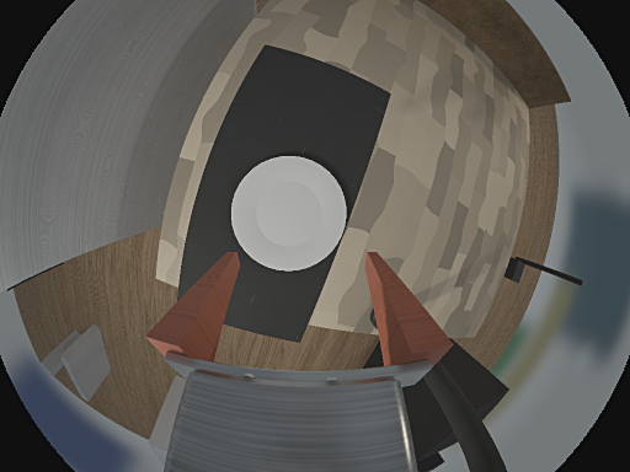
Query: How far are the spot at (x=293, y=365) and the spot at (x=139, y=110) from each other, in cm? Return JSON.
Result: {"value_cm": 184.3}
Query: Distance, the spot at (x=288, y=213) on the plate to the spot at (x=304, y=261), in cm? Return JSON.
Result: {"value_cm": 10.3}
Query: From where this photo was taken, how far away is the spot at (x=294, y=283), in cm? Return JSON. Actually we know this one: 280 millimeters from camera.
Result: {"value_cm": 28}
